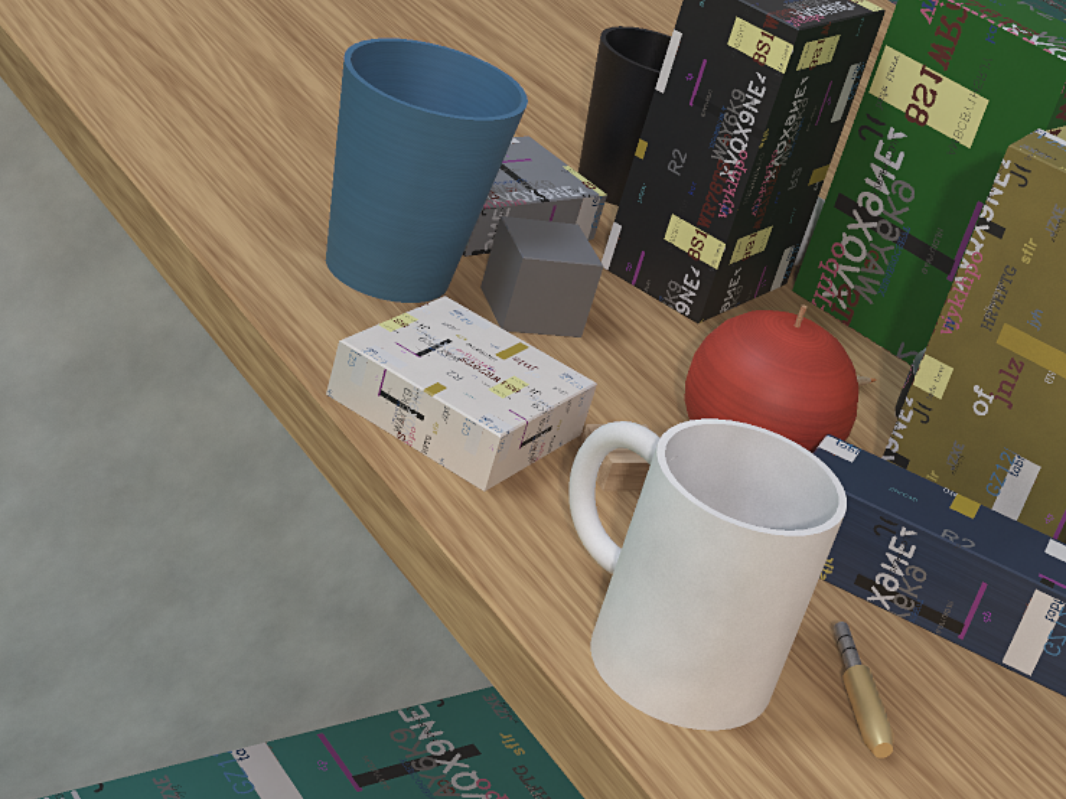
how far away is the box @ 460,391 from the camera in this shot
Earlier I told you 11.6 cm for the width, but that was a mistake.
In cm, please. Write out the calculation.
Real size: about 9.6 cm
Edge pixels: (359, 332), (558, 447)
Apparent size = sqrt((558 - 359)^2 + (447 - 332)^2) = 230 px
Focal length: about 1880 px
Depth = focal length * real size / apparent size = 1880 * 9.6 / 230 = 78.5 cm
